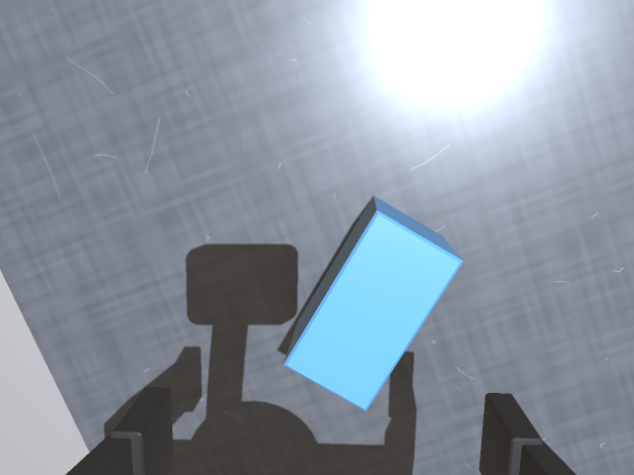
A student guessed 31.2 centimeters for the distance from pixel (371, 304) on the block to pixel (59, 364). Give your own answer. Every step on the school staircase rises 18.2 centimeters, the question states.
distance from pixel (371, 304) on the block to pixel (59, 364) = 17.1 centimeters
